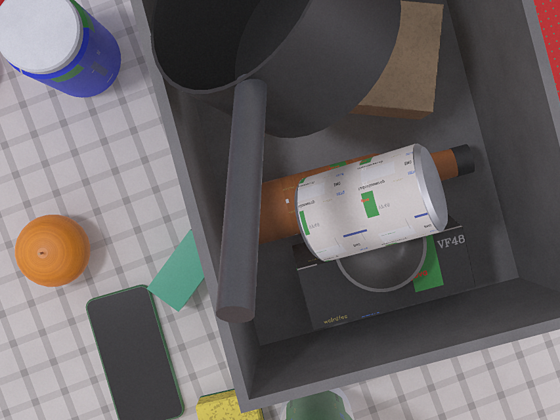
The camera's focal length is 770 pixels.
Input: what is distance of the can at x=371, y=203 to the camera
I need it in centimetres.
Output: 60.5
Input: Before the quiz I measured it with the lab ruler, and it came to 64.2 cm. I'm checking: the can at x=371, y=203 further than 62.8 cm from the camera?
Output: yes
